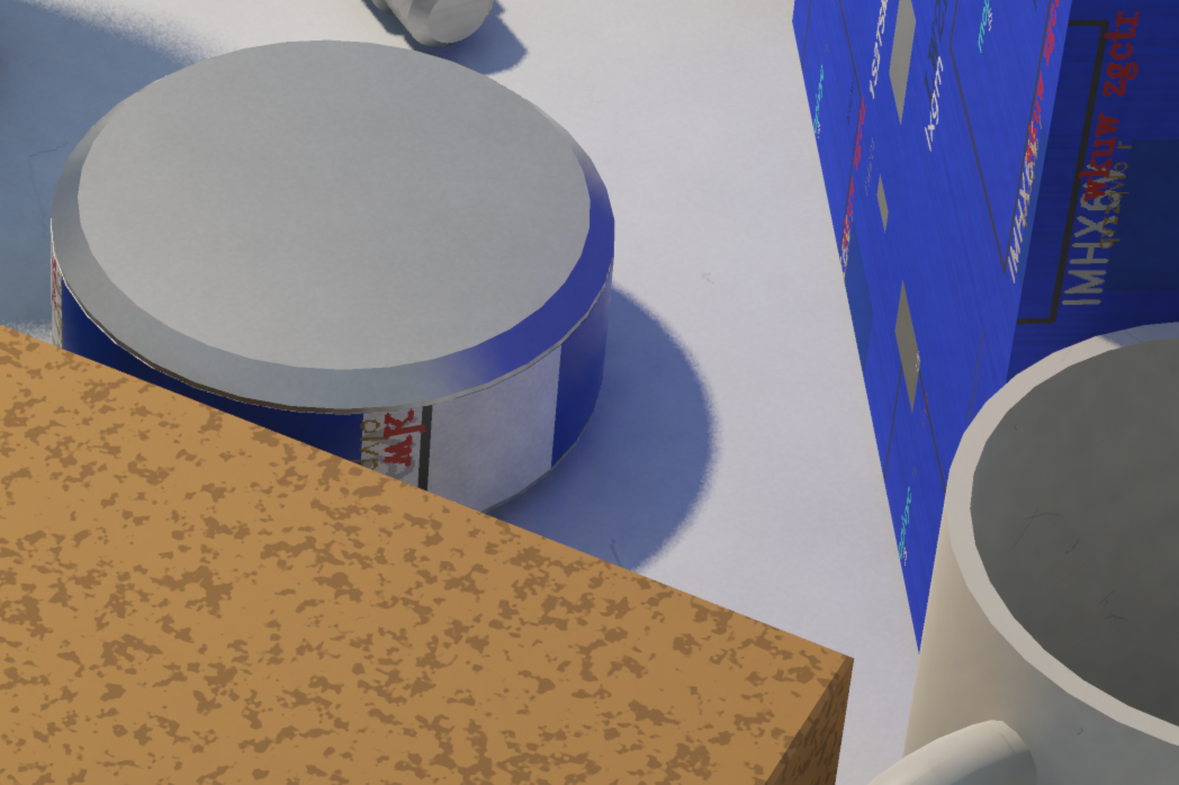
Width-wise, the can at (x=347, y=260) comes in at 0.085 m.
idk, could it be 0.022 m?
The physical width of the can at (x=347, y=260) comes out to 0.085 m.
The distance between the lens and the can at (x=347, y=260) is 0.676 m.
